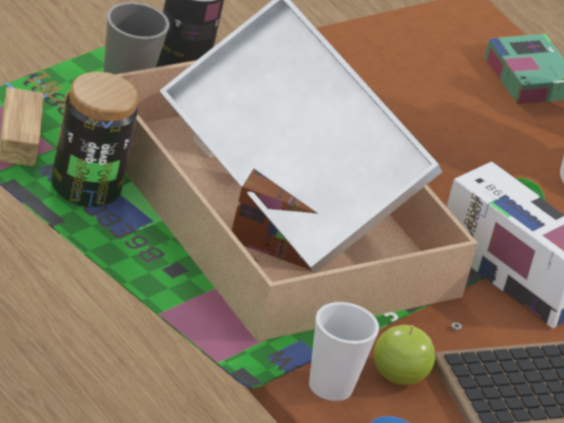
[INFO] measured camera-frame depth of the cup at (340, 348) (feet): 12
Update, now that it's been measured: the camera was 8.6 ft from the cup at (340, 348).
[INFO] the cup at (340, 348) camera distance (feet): 8.6
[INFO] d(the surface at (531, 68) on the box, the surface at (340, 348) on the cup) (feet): 1.6
